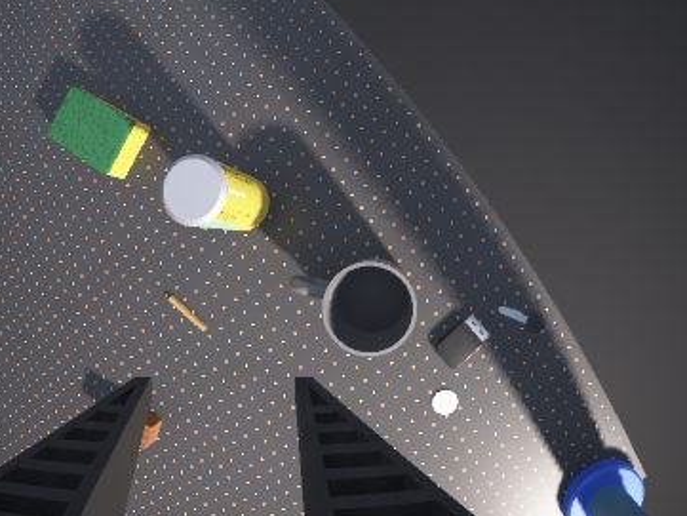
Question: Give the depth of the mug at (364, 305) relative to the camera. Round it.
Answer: 47 cm.

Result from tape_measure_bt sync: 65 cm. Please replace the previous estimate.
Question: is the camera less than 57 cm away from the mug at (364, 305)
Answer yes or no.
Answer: No.

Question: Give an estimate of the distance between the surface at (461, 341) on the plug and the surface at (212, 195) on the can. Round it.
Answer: 36 cm.

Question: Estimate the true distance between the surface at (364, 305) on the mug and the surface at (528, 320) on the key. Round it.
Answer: 22 cm.

